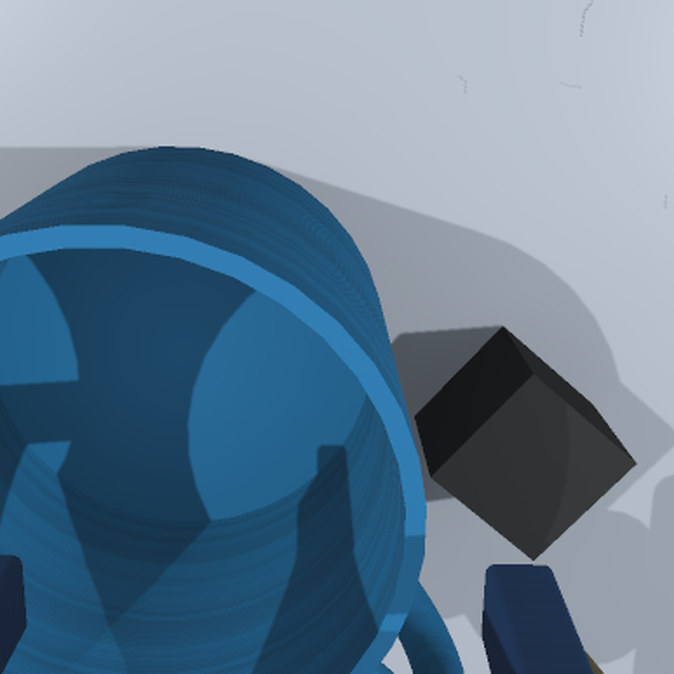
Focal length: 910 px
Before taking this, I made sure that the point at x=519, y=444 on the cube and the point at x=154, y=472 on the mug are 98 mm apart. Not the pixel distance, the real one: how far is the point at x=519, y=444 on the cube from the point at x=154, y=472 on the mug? 98 mm
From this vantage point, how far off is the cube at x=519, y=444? approximately 214 mm
